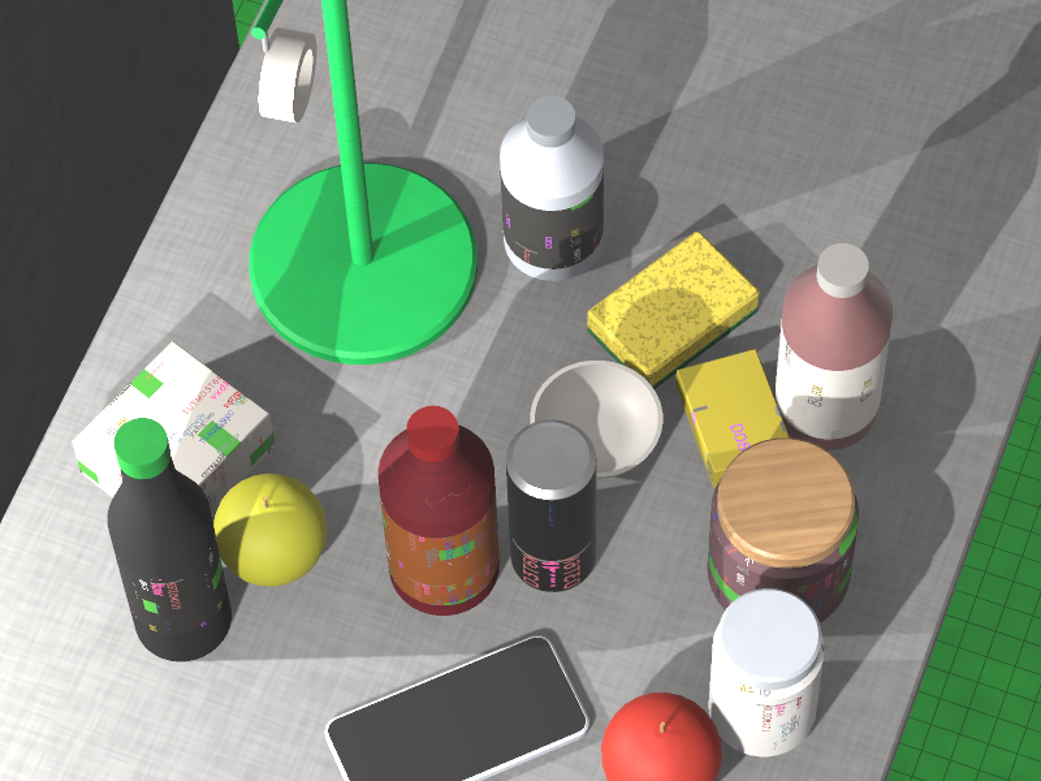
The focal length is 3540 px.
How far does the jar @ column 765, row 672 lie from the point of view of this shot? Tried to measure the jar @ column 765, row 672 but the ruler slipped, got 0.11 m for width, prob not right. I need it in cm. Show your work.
Real size ≈ 6.2 cm
Edge pixels: (712, 665), (820, 679)
Size in pixels = √((820 − 712)² + (679 − 665)²) = 109 px
Depth = focal length × real size ÷ size in pixels = 3540 × 6.2 ÷ 109 = 201.4 cm
